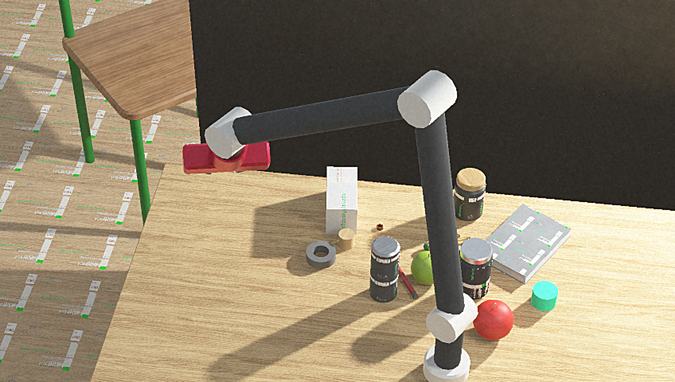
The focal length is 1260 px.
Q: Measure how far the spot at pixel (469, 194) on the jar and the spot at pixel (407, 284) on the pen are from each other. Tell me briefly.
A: Approximately 0.2m.
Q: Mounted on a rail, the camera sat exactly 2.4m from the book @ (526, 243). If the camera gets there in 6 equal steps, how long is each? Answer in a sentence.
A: Going by the figure you gave, it's 0.4m.
